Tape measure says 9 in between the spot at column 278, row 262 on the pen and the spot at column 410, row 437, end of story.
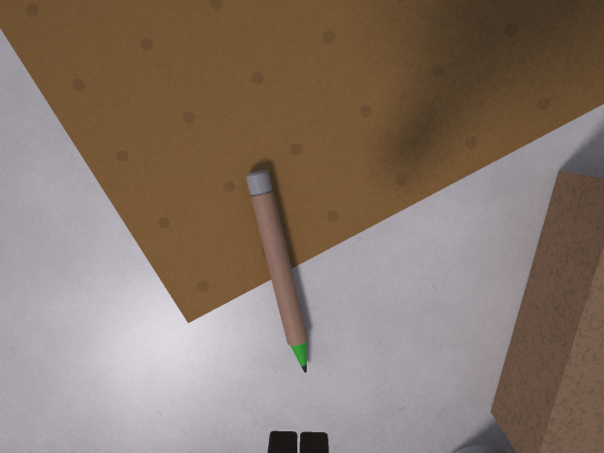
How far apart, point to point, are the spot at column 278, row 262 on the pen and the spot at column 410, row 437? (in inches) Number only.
9
